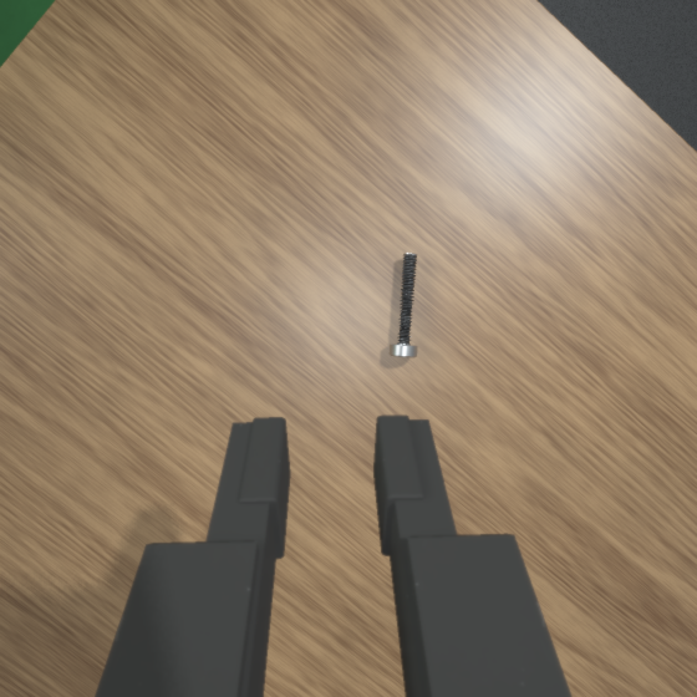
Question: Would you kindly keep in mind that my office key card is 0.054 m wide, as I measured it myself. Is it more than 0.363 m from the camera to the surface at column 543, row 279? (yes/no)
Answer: No.

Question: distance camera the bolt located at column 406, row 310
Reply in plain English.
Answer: About 0.257 m from the camera.

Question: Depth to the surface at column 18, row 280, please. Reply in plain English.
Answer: Close to 0.258 m.

